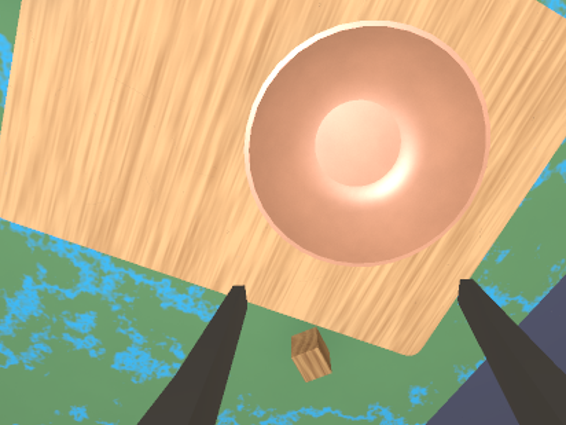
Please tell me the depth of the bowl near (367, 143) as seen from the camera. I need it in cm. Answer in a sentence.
The distance from the camera to the bowl near (367, 143) is 27.8 centimeters.
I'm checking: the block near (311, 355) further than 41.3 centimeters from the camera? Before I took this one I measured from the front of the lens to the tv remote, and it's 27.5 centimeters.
No.
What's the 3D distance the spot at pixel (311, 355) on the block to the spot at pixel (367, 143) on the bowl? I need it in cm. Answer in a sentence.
A straight line from the spot at pixel (311, 355) on the block to the spot at pixel (367, 143) on the bowl would be 18.3 centimeters long.
